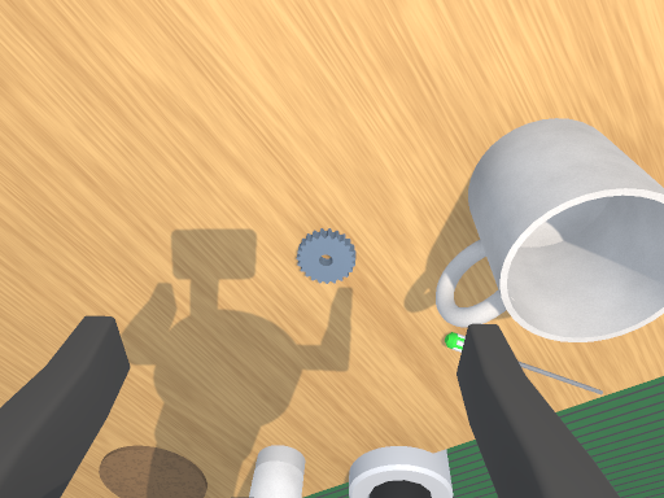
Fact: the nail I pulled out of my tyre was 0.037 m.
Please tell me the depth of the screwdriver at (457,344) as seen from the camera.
0.325 m
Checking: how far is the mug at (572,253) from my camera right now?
0.272 m
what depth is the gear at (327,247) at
0.291 m
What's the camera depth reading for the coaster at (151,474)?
0.449 m
